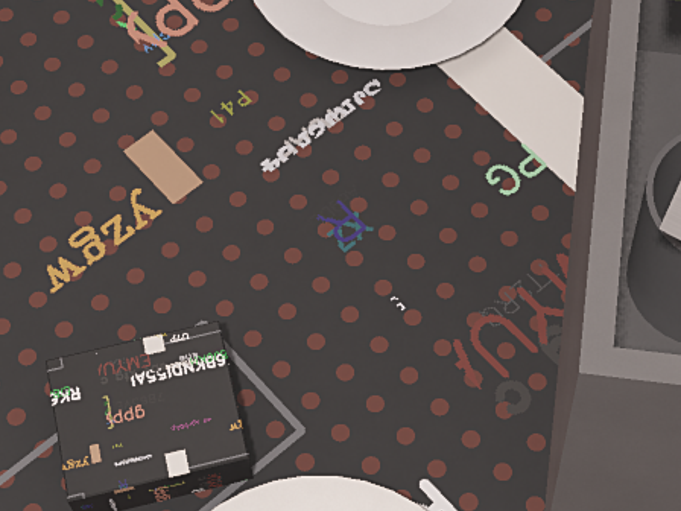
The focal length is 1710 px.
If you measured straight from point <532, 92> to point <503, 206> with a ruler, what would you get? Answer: Just about 0.072 metres.
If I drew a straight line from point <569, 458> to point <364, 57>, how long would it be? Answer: 0.311 metres or so.
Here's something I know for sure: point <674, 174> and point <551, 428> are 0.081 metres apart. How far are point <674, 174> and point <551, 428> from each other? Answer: It comes to 0.081 metres.
